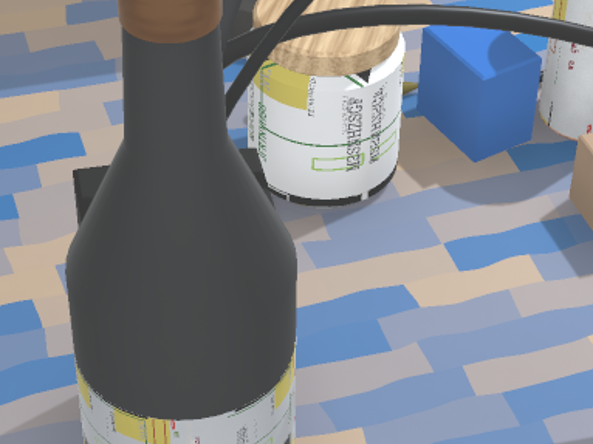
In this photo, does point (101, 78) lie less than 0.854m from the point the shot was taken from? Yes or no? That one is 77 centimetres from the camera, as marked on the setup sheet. yes
